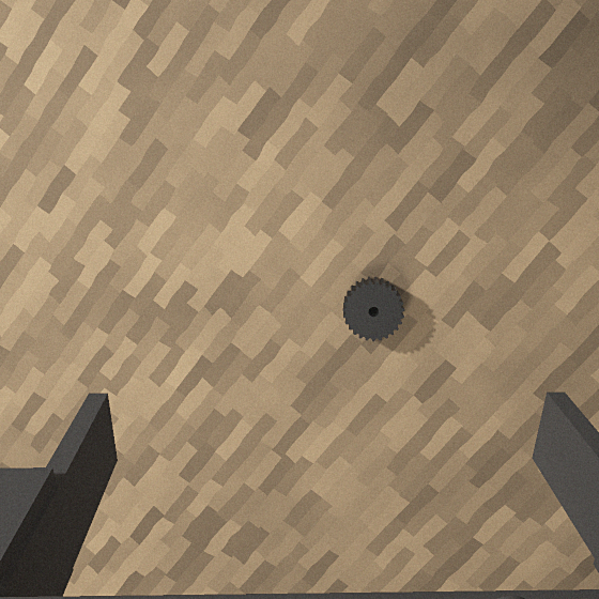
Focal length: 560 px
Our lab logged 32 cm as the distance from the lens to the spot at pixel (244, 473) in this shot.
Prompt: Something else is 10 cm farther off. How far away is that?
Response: 42 cm

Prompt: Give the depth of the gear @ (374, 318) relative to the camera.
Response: 27.9 cm

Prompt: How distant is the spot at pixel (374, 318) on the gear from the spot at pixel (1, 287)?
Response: 20.8 cm

